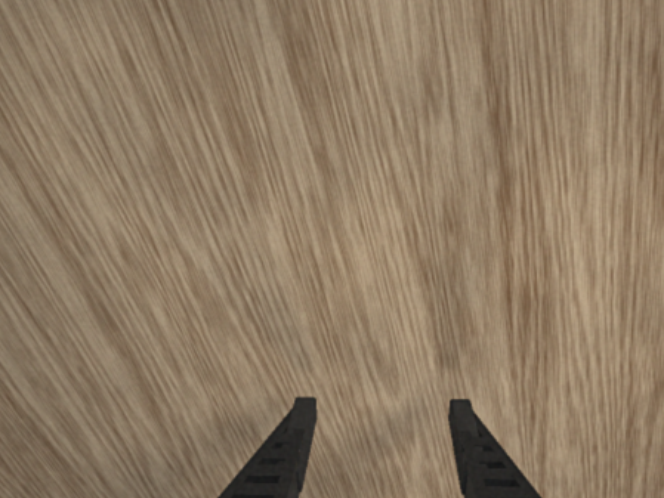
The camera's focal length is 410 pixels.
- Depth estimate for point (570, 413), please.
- ~14.8 centimetres
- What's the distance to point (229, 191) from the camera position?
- ~12.6 centimetres
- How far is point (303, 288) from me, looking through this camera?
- ~13.7 centimetres
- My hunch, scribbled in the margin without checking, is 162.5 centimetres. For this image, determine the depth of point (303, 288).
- ~13.7 centimetres
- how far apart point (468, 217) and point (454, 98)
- ~3.5 centimetres
